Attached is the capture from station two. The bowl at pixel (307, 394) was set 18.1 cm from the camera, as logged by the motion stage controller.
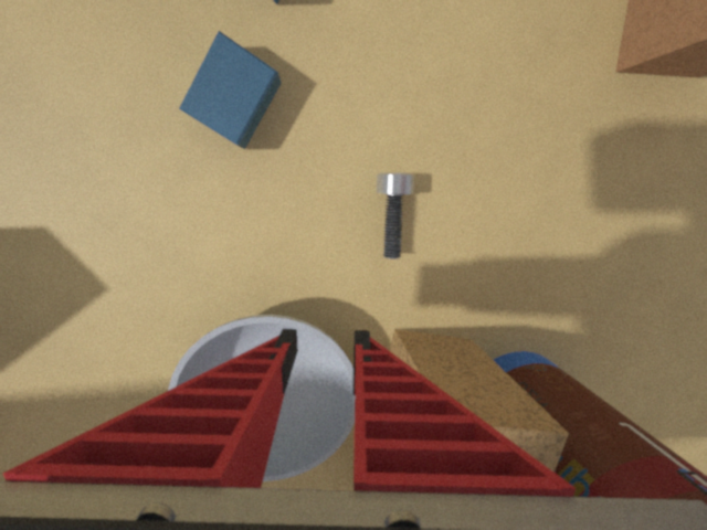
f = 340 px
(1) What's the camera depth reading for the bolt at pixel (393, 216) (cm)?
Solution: approximately 15.6 cm
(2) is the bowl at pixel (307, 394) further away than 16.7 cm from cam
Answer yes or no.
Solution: yes
